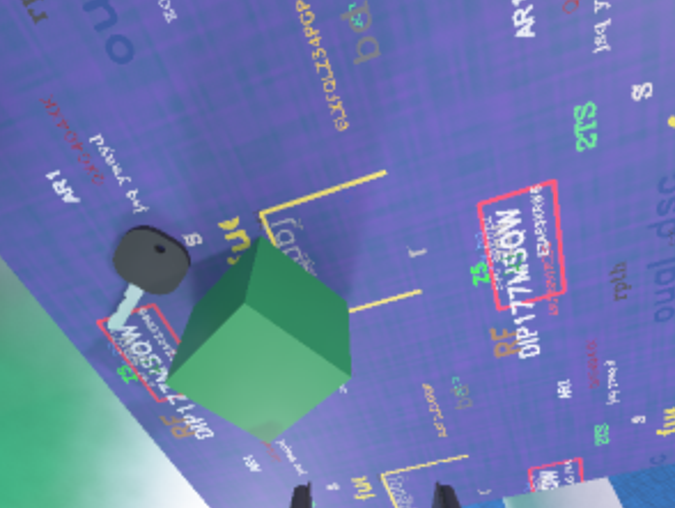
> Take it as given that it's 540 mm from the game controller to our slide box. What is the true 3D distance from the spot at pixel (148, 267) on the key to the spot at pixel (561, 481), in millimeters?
246 mm
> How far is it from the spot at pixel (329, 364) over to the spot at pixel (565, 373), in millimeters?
Straight line: 129 mm.
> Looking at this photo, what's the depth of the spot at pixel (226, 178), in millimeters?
187 mm from the camera.
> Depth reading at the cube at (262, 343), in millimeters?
About 165 mm from the camera.
